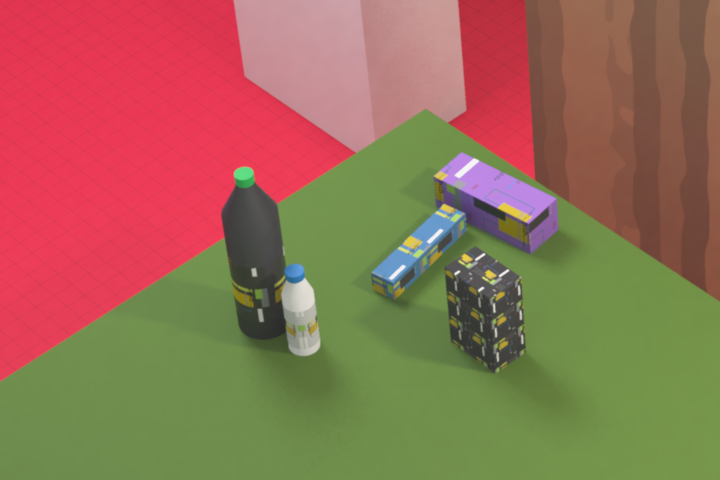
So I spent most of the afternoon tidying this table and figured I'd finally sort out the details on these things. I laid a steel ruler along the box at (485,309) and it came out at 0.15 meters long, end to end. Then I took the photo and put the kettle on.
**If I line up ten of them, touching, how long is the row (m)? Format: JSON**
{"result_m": 1.5}

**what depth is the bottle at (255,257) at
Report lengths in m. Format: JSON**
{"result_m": 3.34}

